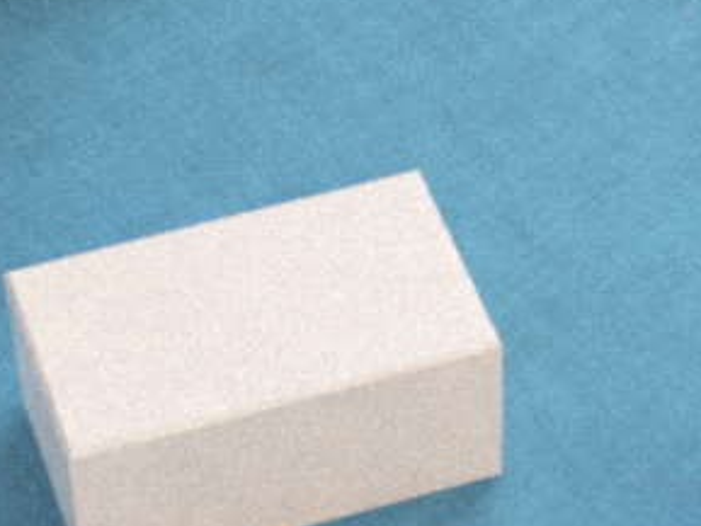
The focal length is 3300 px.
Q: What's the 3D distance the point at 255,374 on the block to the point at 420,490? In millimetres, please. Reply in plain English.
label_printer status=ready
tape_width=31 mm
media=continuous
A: About 35 mm.
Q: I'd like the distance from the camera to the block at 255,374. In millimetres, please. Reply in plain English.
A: Approximately 449 mm.
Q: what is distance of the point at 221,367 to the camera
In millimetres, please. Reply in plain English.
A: The point at 221,367 sits about 450 mm away.
